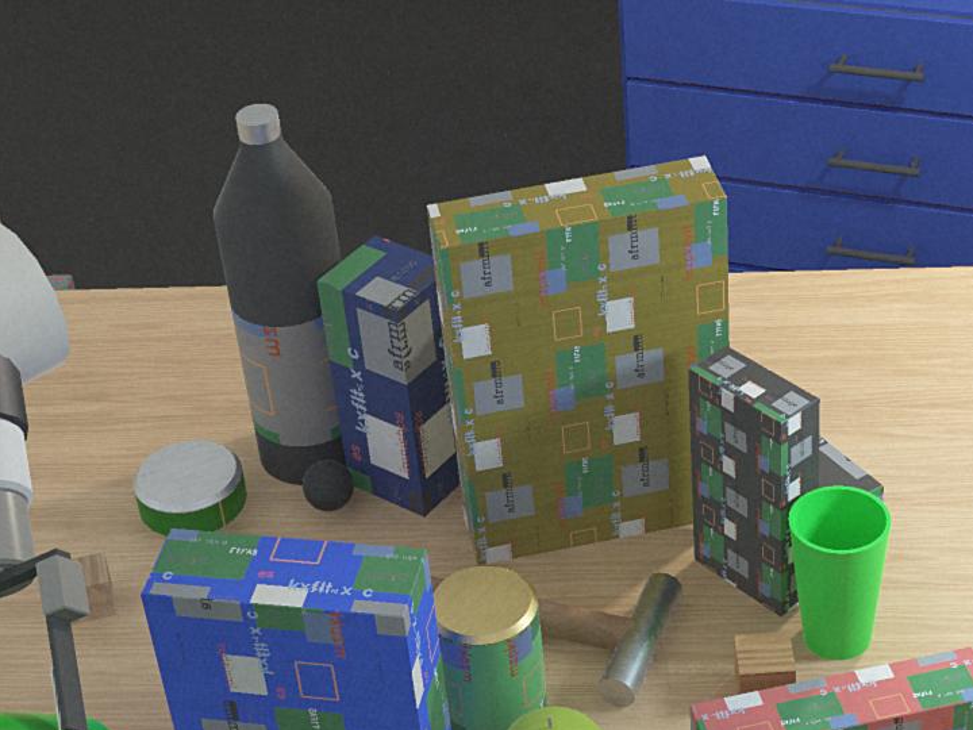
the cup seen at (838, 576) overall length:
0.12 metres
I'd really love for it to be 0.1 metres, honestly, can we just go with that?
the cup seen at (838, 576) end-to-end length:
0.12 metres
